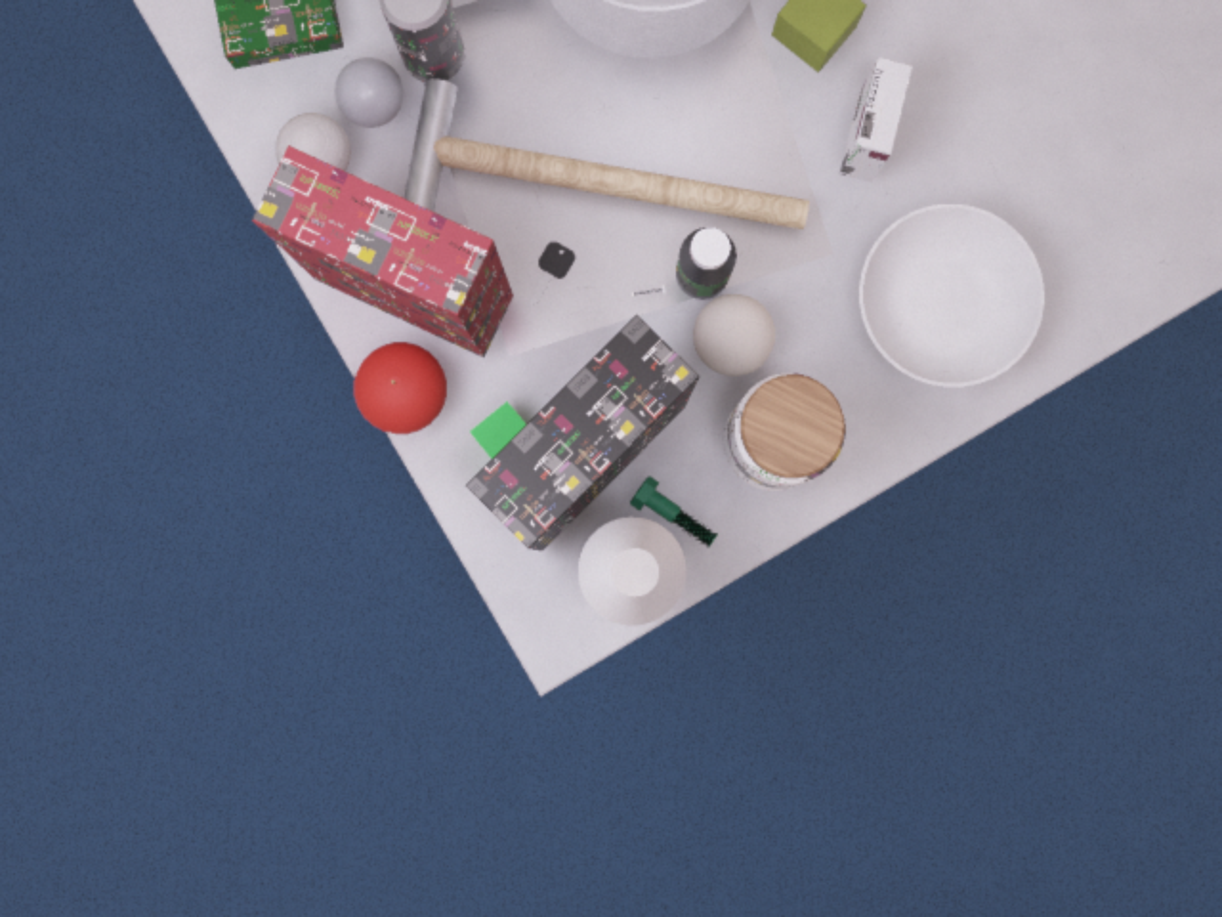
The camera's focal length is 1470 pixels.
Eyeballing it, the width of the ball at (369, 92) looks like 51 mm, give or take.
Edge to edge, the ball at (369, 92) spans 55 mm.
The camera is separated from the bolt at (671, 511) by 1204 mm.
